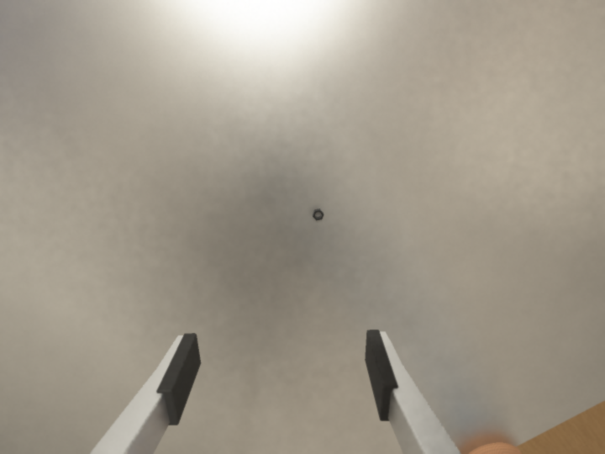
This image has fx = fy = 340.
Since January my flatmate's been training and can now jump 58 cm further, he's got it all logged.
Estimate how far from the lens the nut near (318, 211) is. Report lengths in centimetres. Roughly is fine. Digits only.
32

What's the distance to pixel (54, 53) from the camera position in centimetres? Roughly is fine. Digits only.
26

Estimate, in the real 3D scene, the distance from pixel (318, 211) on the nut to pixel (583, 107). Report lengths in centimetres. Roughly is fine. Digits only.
25

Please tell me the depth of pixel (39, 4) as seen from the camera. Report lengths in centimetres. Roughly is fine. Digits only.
25

